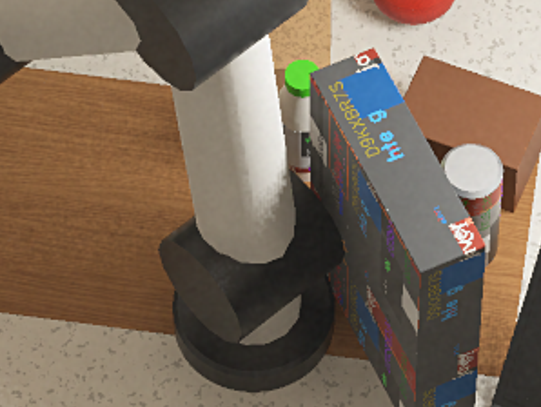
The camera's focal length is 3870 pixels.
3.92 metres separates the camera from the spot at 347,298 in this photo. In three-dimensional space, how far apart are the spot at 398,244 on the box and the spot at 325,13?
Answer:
~0.49 metres
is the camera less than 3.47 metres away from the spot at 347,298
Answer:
No
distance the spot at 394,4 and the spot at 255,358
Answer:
~0.44 metres
